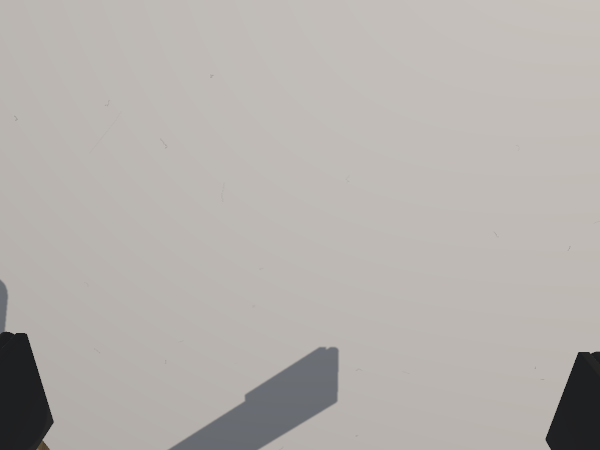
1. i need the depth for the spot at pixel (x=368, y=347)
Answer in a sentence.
The z-distance from the camera to the spot at pixel (x=368, y=347) is 137mm.
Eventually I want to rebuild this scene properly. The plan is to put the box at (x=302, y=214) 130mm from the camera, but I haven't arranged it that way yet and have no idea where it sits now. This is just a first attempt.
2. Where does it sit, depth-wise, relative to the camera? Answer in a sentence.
In camera coordinates, the box at (x=302, y=214) has a depth of 120mm.
